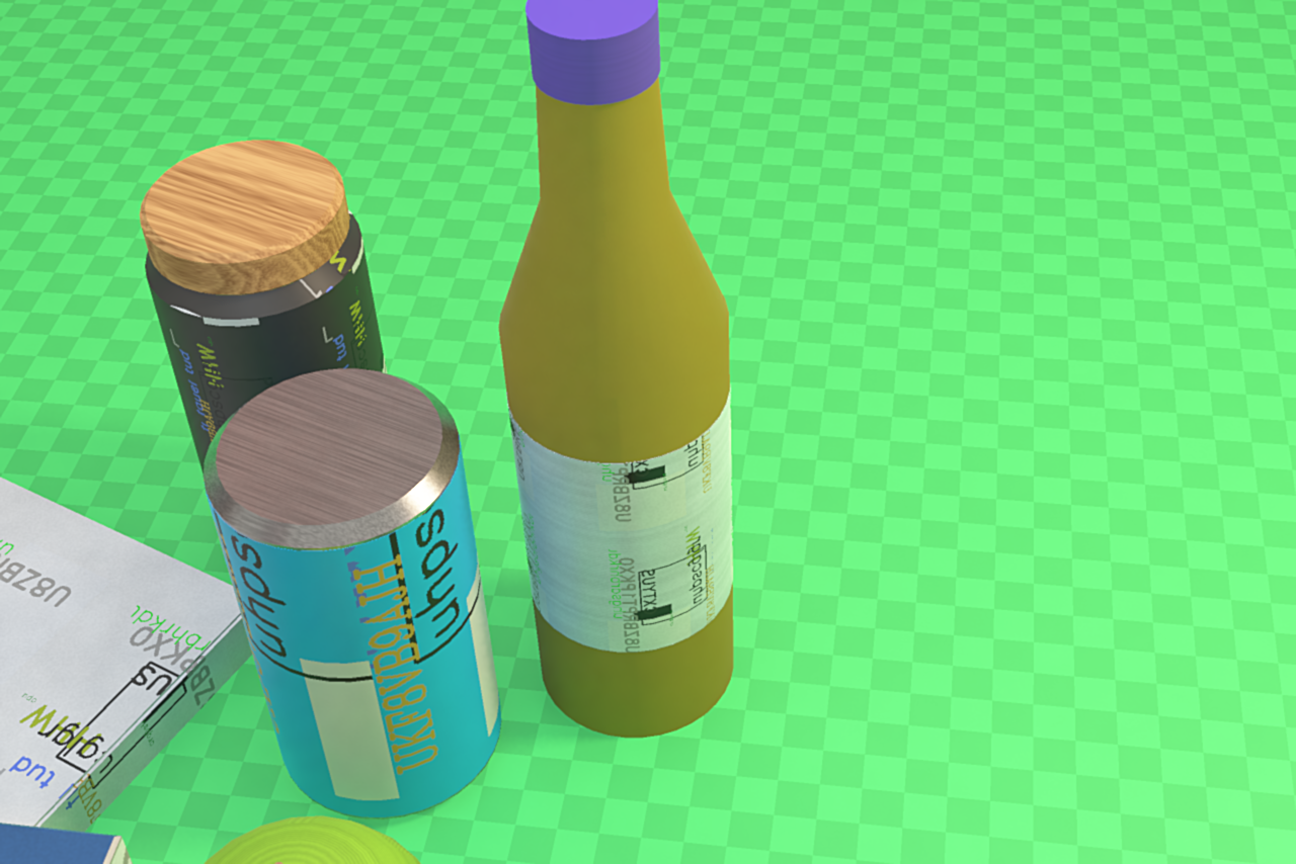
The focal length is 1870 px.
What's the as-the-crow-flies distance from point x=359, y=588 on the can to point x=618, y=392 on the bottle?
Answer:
8.2 centimeters
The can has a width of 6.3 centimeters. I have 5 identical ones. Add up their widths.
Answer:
That would be 31.5 centimeters.
